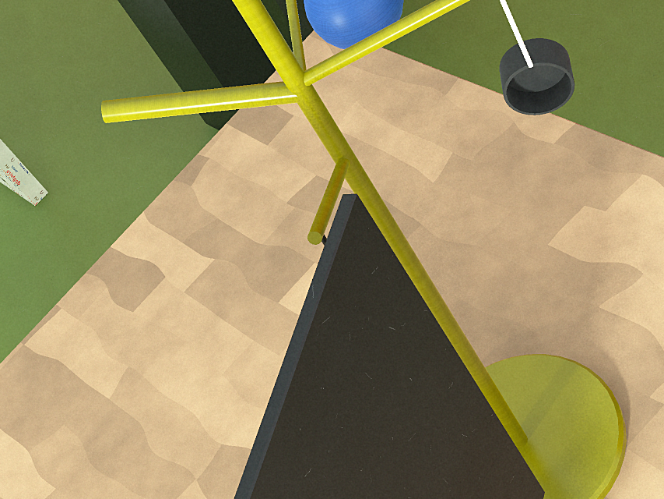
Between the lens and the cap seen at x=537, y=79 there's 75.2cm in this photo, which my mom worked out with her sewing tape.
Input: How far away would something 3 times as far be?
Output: 225.6cm.
